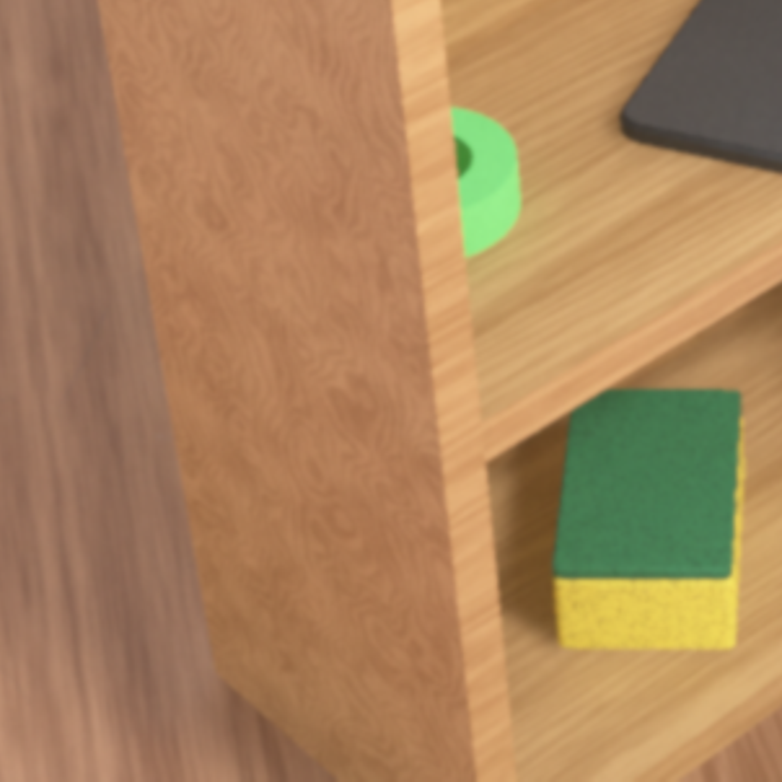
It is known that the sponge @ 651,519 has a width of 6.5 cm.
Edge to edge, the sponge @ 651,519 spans 6.5 cm.
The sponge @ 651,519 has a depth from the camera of 114.8 cm.
